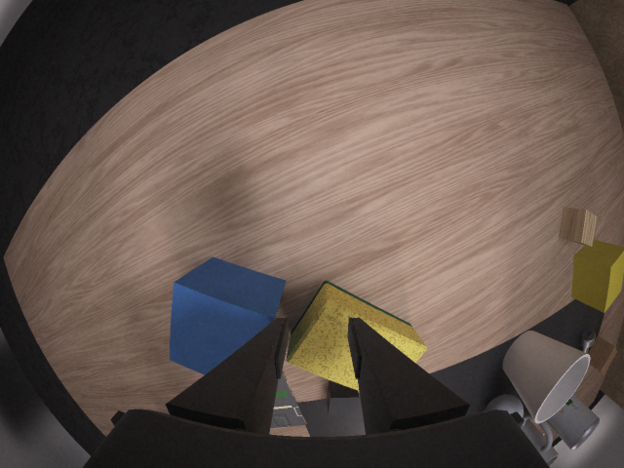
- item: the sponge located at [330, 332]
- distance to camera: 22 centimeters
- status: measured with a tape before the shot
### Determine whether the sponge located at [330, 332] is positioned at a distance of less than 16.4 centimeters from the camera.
No.

